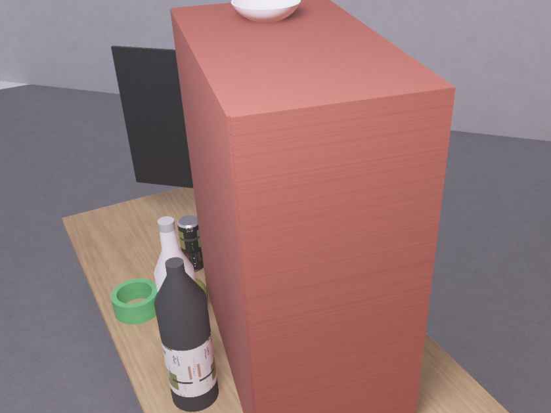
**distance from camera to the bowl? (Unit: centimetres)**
Close to 100.5 cm.

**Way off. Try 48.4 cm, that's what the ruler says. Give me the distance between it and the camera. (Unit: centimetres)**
It's 48.4 cm, as stated.

